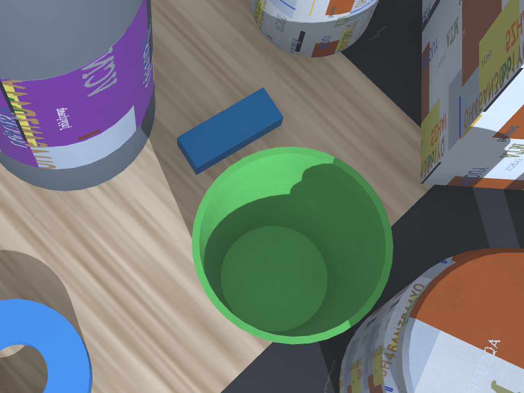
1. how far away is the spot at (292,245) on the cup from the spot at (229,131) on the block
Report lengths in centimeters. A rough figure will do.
6
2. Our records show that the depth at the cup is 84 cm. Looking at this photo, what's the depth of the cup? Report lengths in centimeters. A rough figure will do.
84
